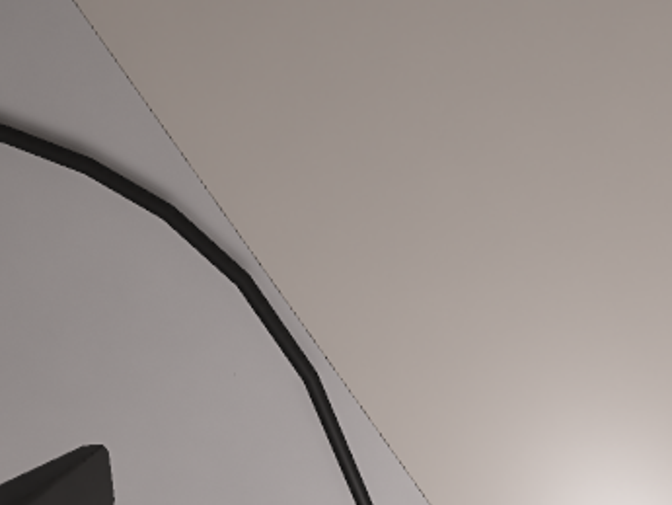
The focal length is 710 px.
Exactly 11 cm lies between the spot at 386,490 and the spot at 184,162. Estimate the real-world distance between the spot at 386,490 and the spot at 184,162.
11 cm
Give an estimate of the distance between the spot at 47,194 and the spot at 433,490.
Straight line: 14 cm.
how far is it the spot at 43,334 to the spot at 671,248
18 cm
